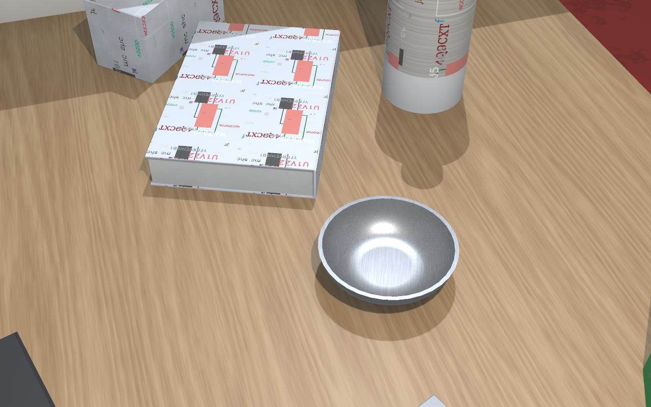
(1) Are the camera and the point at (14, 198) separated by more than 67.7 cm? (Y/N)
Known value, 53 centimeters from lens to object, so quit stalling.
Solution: N
